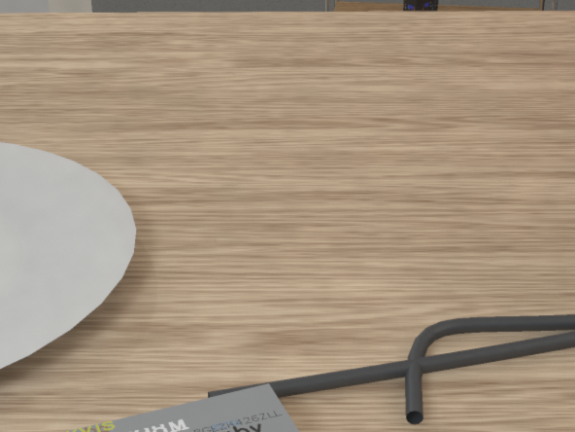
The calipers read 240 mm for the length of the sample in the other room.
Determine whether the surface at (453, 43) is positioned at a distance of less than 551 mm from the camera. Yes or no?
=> No.
